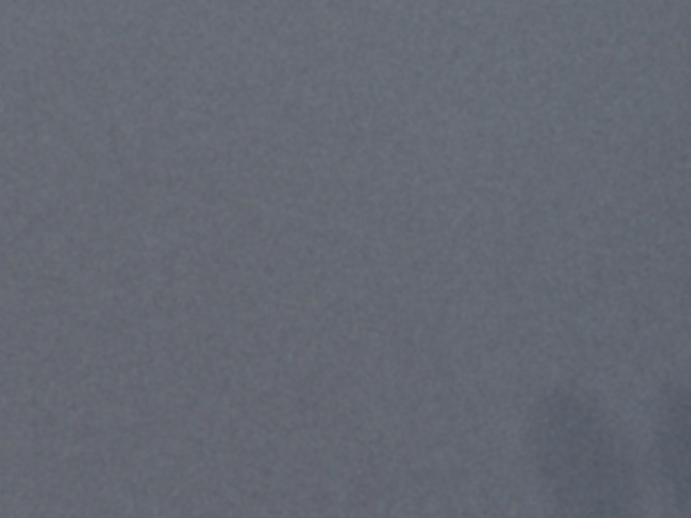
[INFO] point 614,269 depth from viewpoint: 35.3 centimetres.
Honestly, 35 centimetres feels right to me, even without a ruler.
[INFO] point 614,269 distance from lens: 35.3 centimetres.
